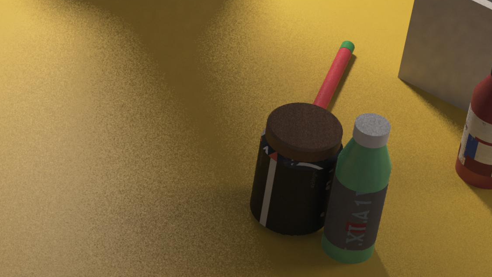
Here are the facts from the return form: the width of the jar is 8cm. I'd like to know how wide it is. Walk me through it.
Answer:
Actual span ≈ 8.0 cm (your figure)
So the width is 8.0 cm.
